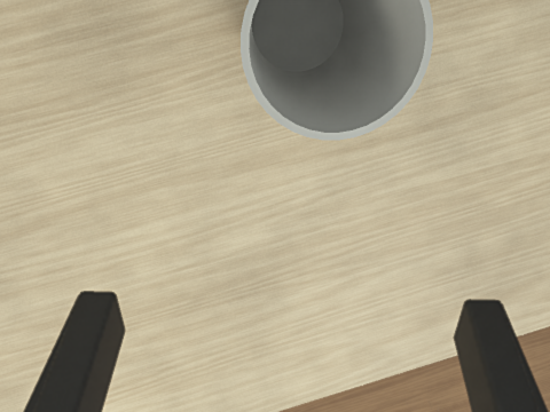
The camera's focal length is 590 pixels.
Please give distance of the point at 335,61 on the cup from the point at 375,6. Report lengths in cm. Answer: 3.9 cm
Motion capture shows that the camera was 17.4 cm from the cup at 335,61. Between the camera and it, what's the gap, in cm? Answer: 17.4 cm
